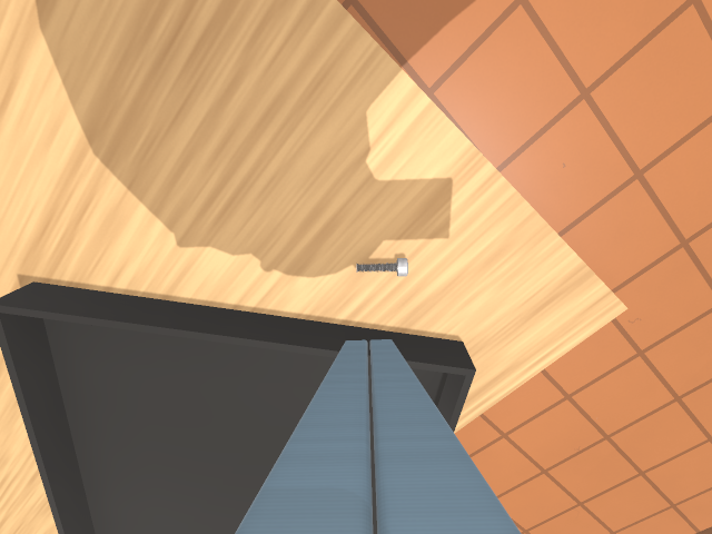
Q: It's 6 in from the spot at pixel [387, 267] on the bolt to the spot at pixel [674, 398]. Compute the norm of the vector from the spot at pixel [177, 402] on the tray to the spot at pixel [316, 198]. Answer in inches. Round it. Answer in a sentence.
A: From the spot at pixel [177, 402] on the tray to the spot at pixel [316, 198] it is 5 in.
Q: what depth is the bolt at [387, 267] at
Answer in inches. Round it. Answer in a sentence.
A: The distance from the camera to the bolt at [387, 267] is 5 in.
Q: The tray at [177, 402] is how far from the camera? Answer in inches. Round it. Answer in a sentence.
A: Relative to the camera, the tray at [177, 402] sits at a depth of 6 in.
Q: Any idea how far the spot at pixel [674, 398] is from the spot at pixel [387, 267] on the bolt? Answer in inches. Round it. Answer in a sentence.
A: In the real scene, the spot at pixel [387, 267] on the bolt and the spot at pixel [674, 398] are separated by 6 in, point to point.
